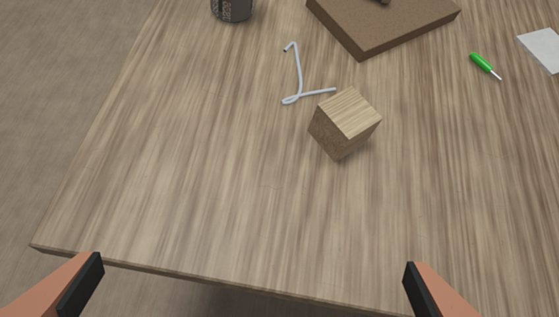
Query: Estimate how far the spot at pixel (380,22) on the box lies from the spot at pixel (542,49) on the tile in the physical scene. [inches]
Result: It comes to 9.6 inches.
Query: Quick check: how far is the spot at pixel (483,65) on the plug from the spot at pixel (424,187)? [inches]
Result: My estimate is 8.2 inches.
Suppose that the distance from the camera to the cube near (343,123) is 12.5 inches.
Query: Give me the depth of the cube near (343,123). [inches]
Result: Depth: 12.5 inches.
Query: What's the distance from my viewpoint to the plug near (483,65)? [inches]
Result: Depth: 17.4 inches.
